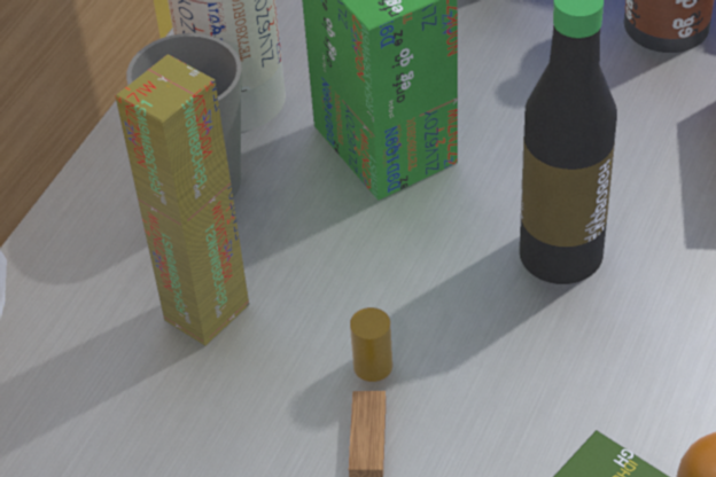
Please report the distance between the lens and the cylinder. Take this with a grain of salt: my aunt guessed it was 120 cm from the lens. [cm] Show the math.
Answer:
Physical size ≈ 2.5 cm
Opposite edges: (351, 345), (390, 343)
Apparent size = √((390 − 351)² + (345 − 343)²) = 39 px
Focal length ≈ 1660 px
Depth = focal length × physical size ÷ apparent size = 1660 × 2.5 ÷ 39 = 106.4 cm
